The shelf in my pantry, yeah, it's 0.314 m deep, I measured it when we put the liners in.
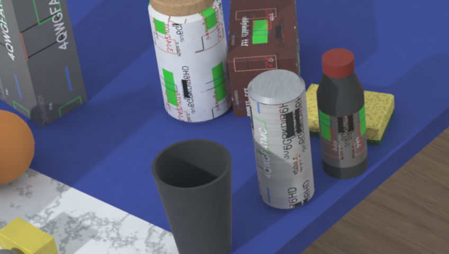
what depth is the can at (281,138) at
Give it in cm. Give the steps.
True span ≈ 5.2 cm
Edges: (253, 143), (309, 136)
Span in pixels = √((309 - 253)² + (143 - 136)²) = 56 px
Focal length ≈ 1280 px
Depth = focal length × true span / span in pixels = 1280 × 5.2 / 56 = 118.9 cm
